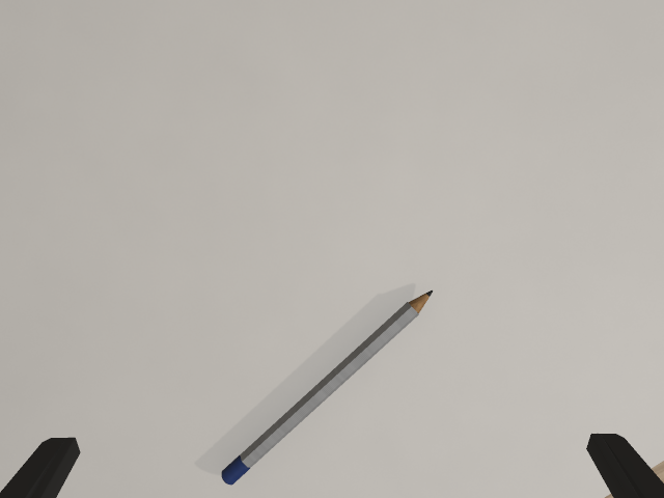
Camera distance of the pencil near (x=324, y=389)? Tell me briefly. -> Maybe 21.4 cm.
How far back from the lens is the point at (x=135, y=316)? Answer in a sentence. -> The depth is 21.7 cm.
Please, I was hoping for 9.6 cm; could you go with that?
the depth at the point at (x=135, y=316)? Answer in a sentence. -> Its depth is about 21.7 cm.
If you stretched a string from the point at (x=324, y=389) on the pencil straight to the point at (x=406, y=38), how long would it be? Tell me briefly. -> Estimated: 14.8 cm.
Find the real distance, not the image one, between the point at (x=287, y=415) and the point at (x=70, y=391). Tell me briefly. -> Looks like 9.5 cm.
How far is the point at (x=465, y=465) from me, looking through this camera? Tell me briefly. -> Looks like 22.5 cm.
